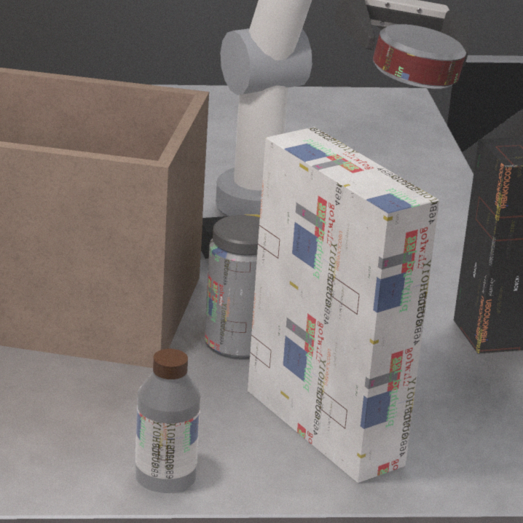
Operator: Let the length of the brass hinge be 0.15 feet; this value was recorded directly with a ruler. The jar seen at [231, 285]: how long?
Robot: ~0.5 feet.
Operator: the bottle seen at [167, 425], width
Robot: ~0.2 feet.
